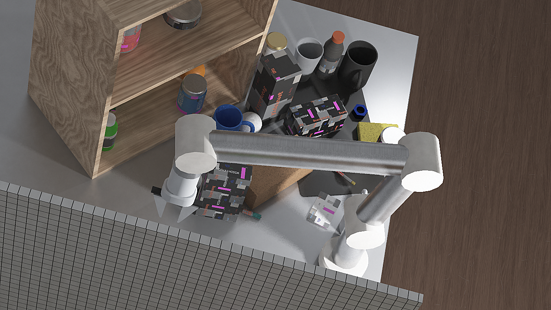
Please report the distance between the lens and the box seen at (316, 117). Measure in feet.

10.3

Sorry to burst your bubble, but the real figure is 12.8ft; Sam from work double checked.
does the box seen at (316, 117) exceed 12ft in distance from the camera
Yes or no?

Yes.

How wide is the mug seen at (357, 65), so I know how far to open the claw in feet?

0.3

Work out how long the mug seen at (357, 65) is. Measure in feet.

0.5

